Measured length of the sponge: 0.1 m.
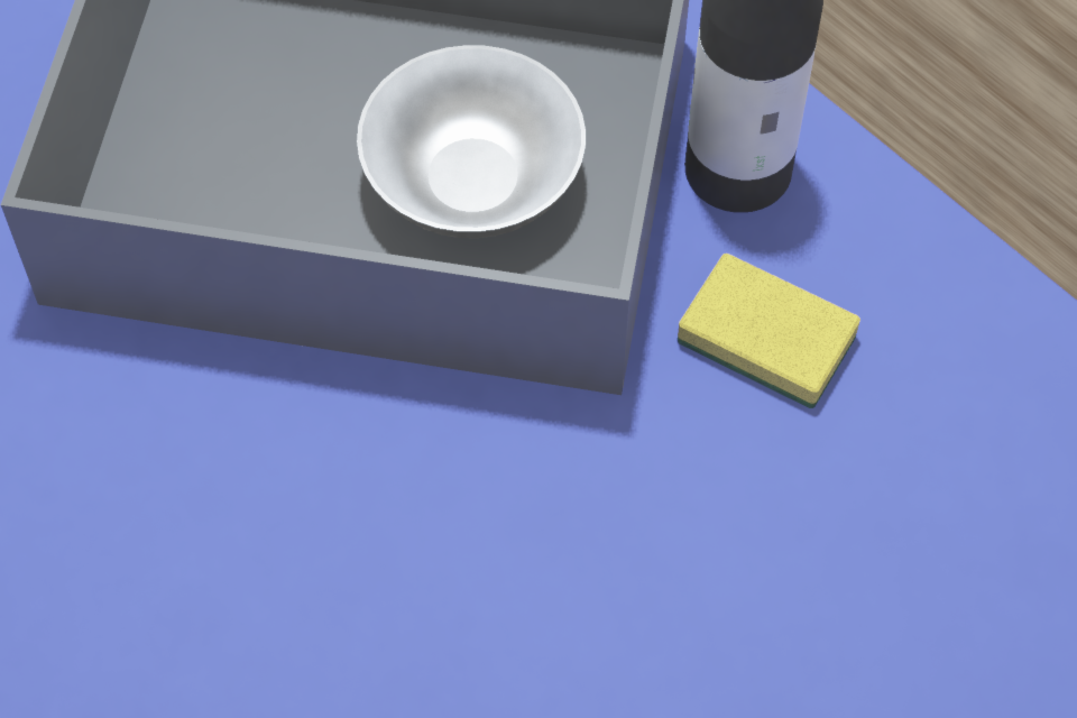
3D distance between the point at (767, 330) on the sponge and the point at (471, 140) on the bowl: 0.25 m.
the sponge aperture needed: 0.07 m.
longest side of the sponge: 0.1 m.
